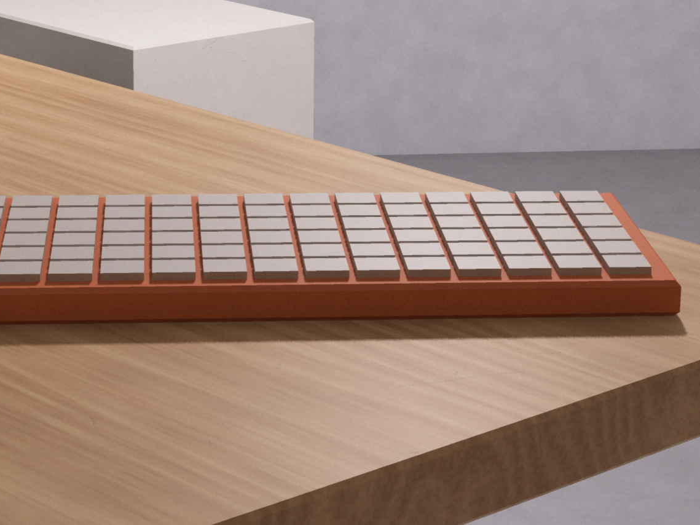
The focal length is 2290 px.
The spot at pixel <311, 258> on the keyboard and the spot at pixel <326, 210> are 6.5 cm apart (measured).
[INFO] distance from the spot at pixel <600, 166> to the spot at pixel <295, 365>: 329.5 cm.
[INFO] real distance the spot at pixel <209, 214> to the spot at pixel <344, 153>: 17.3 cm.
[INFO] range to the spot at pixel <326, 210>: 88.3 cm.
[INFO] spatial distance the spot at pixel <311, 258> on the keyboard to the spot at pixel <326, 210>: 6.5 cm.
